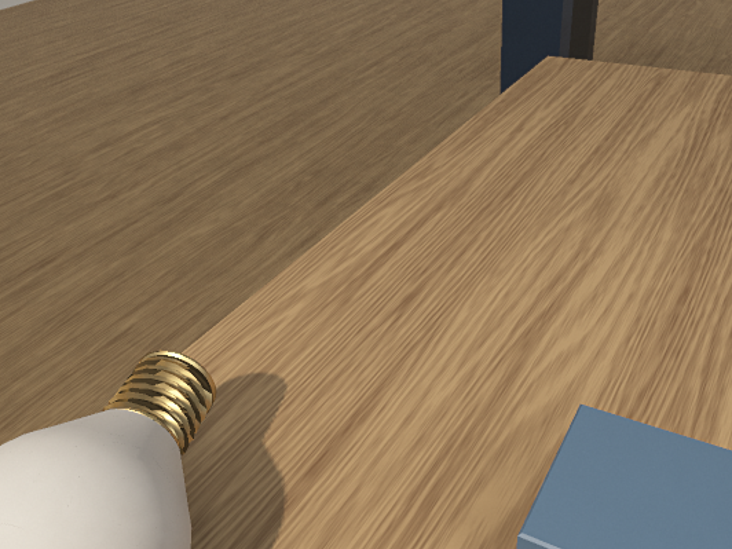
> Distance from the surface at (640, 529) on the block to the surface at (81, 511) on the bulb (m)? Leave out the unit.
0.116
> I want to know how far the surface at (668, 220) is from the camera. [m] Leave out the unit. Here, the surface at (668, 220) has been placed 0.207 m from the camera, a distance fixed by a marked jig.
0.207
